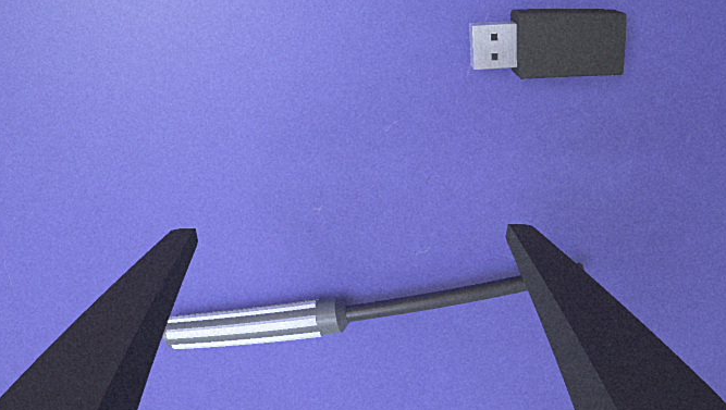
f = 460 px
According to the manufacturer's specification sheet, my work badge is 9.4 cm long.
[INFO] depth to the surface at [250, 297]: 16.6 cm
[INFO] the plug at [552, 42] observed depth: 10.7 cm
